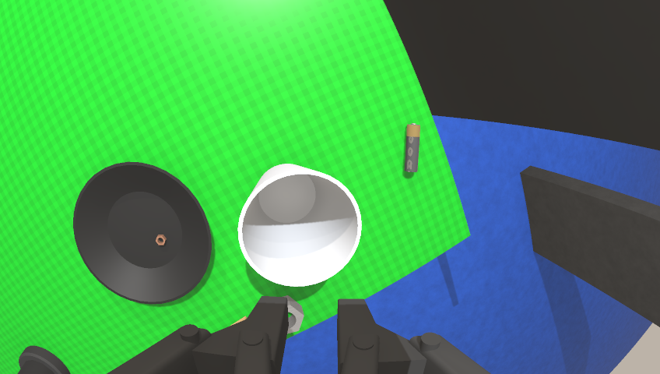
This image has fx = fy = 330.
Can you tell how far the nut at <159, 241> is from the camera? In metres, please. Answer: 0.309
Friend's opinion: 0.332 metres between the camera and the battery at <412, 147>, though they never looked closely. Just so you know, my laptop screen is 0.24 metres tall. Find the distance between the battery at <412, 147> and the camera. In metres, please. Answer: 0.339
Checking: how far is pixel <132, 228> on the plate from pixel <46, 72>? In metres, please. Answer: 0.195
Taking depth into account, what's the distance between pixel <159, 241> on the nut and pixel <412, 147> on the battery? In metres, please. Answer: 0.28
